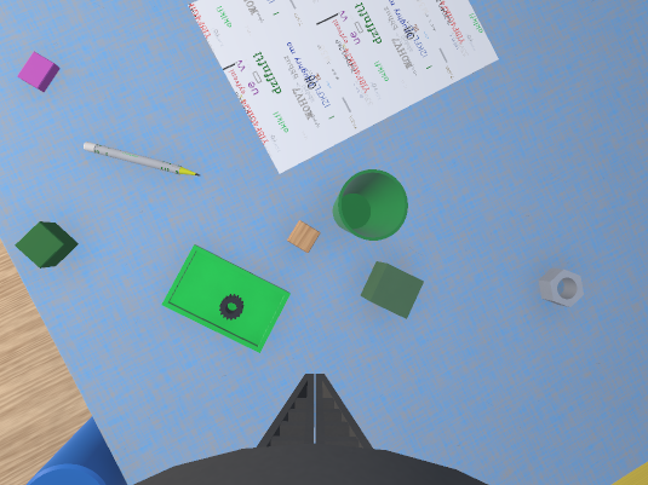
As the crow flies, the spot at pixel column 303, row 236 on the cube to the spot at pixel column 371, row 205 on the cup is 9 centimetres.
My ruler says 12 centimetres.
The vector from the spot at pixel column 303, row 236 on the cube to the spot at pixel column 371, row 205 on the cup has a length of 12 centimetres.
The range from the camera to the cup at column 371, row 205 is 63 centimetres.
